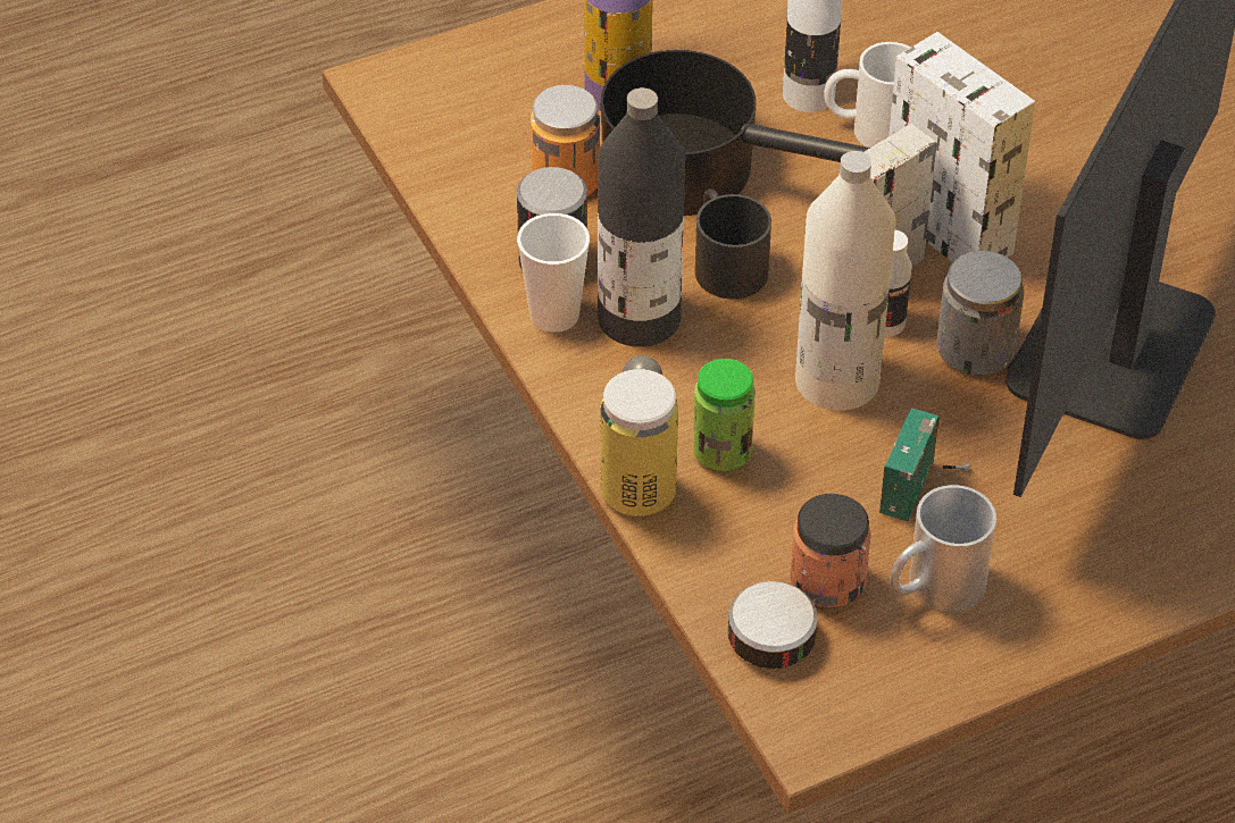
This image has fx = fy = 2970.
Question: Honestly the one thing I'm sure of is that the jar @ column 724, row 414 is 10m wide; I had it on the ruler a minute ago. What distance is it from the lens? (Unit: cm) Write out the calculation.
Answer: 10m can't be right, so I'll go by the picture.
Real size: about 5.9 cm
Opposite edges: (695, 413), (754, 415)
Apparent size = sqrt((754 - 695)^2 + (415 - 413)^2) = 59 px
Distance from the camera = focal length * real size / apparent size = 2970 * 5.9 / 59 = 297.0 cm
